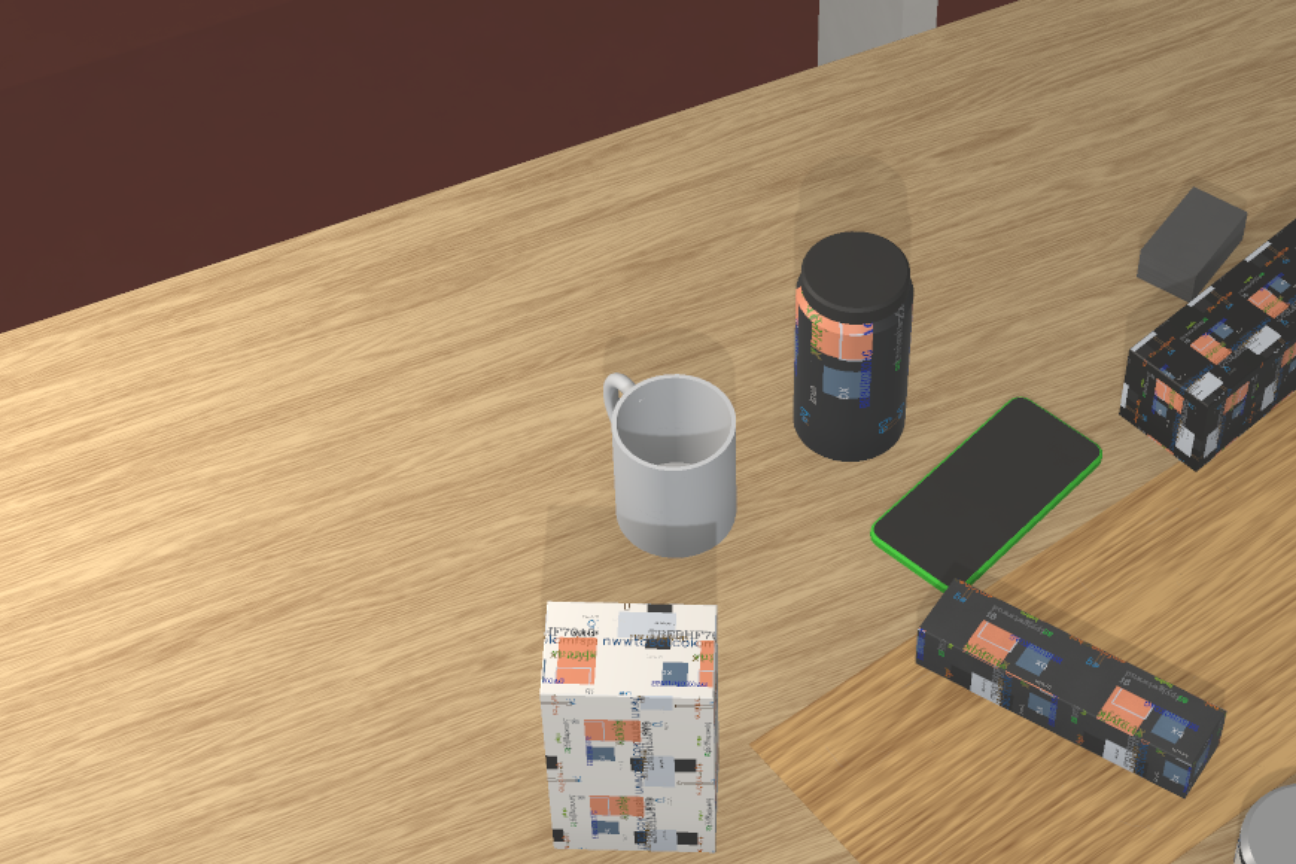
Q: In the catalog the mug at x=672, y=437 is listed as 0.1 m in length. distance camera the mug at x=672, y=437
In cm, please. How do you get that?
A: Actual size ≈ 10.0 cm, as given
Edges: (669, 374), (669, 556)
Size in pixels = 556 − 374 = 182 px
Focal length ≈ 3050 px
Distance = focal length × actual size ÷ size in pixels = 3050 × 10.0 ÷ 182 = 167.6 cm
